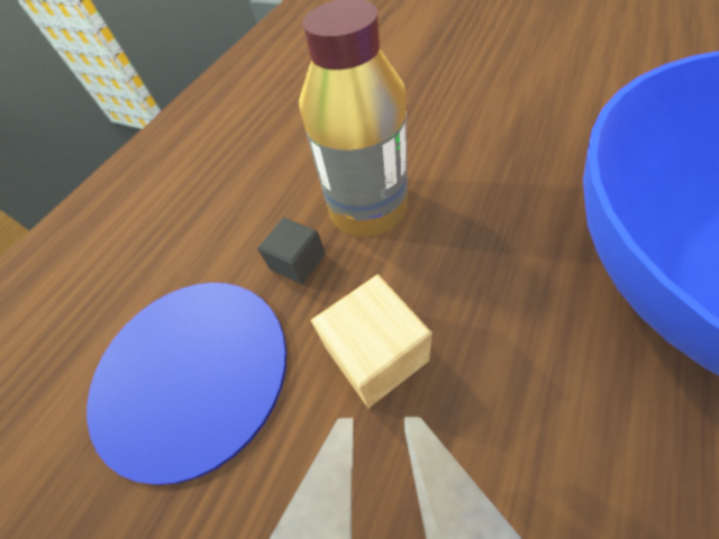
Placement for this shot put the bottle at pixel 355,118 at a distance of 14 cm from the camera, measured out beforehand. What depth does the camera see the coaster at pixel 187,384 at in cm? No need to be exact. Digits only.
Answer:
16
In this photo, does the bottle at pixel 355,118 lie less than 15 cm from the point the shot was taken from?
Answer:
Yes.
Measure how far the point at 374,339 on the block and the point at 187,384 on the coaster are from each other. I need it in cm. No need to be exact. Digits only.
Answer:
9
